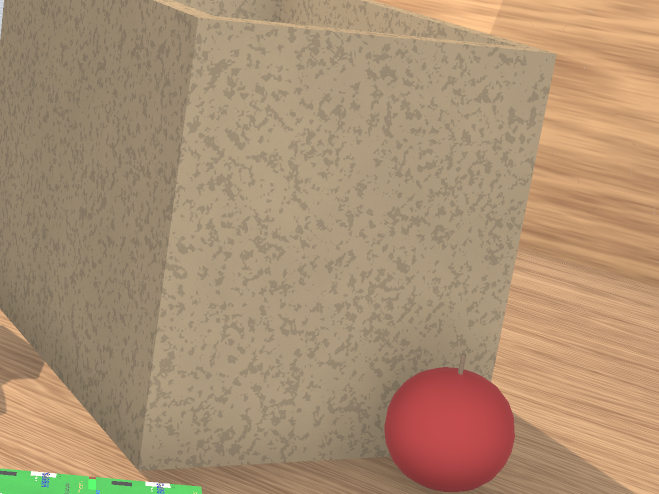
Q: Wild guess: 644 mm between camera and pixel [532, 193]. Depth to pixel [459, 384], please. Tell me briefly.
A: Along the camera's viewing axis, pixel [459, 384] is 718 mm out.
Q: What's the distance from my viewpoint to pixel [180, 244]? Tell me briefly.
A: The camera is separated from pixel [180, 244] by 675 mm.
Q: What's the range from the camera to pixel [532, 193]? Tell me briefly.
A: The scene depth at pixel [532, 193] is 1290 mm.
